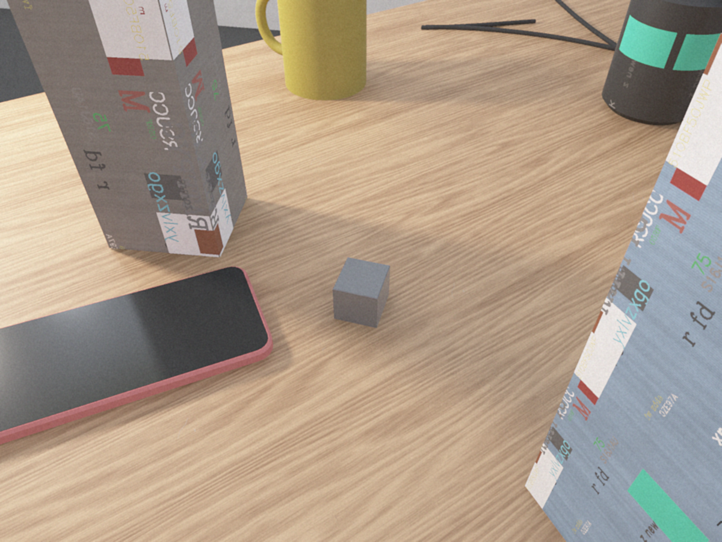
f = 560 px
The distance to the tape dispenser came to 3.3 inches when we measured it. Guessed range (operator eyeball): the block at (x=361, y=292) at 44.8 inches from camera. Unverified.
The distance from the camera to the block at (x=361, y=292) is 12 inches.
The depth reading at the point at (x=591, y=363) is 7.2 inches.
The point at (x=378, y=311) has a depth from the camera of 12.2 inches.
